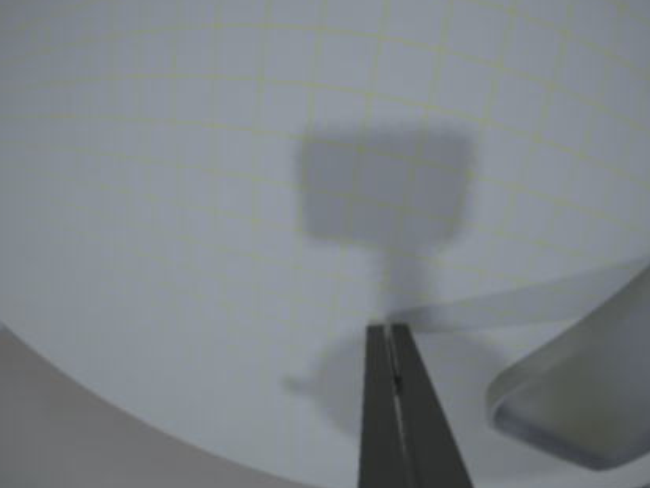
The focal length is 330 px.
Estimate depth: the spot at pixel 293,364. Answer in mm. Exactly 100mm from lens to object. 100
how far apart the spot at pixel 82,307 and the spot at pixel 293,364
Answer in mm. 108
